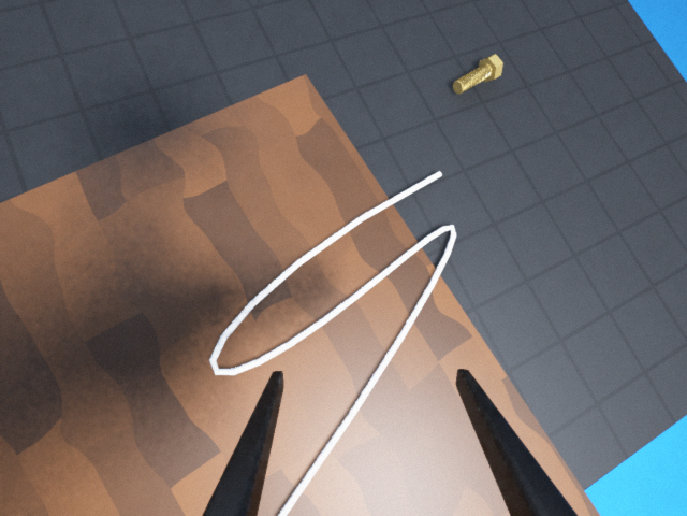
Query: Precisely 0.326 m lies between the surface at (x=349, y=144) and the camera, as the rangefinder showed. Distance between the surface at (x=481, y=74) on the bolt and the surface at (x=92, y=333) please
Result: 0.408 m
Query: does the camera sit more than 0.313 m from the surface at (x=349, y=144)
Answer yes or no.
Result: yes
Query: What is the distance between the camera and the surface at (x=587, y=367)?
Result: 0.31 m
